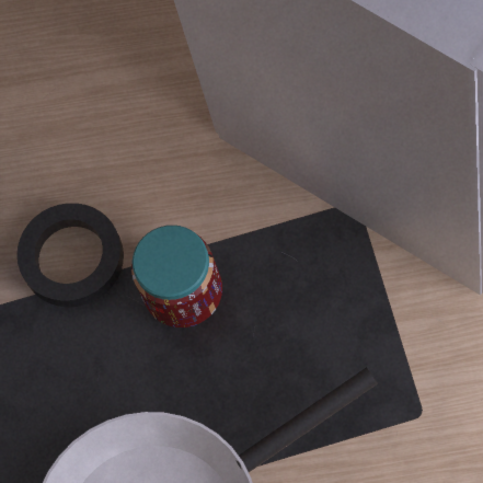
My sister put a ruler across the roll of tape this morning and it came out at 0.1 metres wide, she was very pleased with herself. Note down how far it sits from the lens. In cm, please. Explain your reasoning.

Physical size = 10.0 cm (as stated)
Edge pixels: (24, 278), (116, 231)
Size in pixels = sqrt((116 - 24)**2 + (278 - 231)**2) = 103 px
Focal length ~ 2180 px
Depth = focal length * physical size / size in pixels = 2180 * 10.0 / 103 = 211.7 cm
